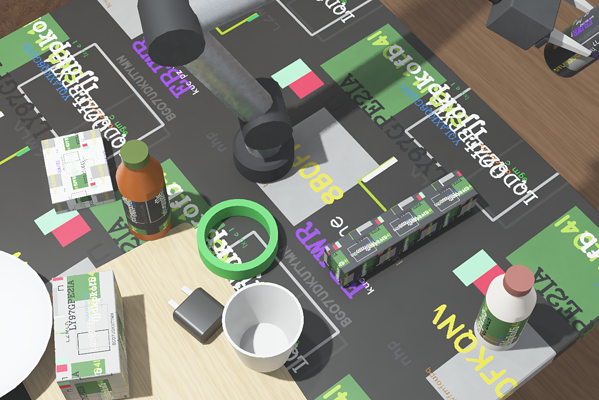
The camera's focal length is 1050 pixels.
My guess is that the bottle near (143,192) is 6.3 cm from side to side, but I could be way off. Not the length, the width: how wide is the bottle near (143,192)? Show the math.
Distance ≈ 115.7 cm
Edge pixels: (120, 194), (165, 185)
Size in pixels = √((165 - 120)² + (194 - 185)²) = 46 px
Physical size = distance × size in pixels / focal length = 115.7 × 46 / 1050 = 5.1 cm
